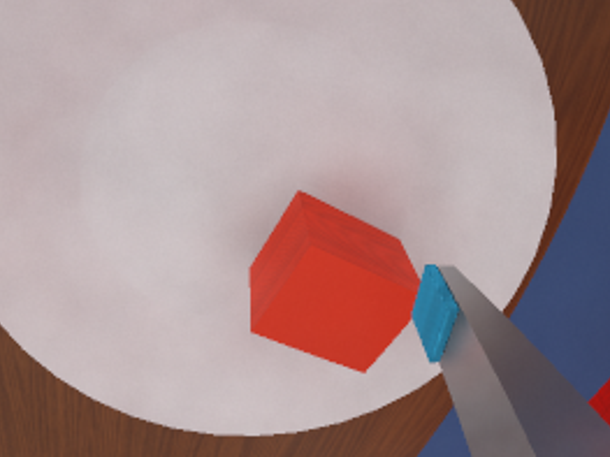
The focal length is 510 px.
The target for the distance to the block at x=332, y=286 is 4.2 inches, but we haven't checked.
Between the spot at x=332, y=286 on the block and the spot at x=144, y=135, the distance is 2.8 inches.
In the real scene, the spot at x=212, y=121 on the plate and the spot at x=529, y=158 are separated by 3.8 inches, point to point.
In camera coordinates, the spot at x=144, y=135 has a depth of 5.8 inches.
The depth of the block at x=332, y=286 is 5.5 inches.
